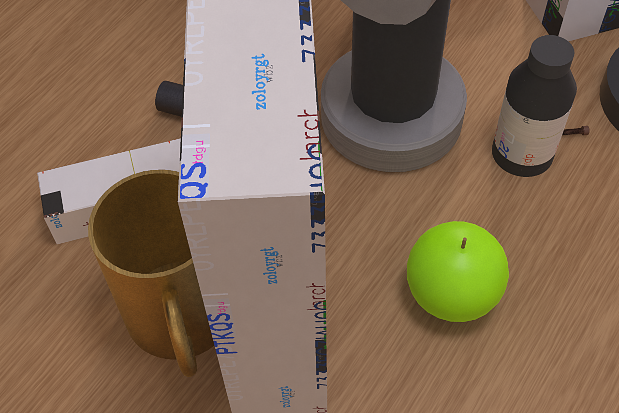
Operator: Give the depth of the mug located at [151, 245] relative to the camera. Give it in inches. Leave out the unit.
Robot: 24.5
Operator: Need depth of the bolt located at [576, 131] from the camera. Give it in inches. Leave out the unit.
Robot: 28
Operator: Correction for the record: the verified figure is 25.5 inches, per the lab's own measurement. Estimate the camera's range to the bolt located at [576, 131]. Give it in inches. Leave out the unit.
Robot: 25.5
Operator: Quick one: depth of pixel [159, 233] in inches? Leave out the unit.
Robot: 22.1
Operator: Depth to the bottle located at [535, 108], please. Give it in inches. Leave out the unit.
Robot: 22.5
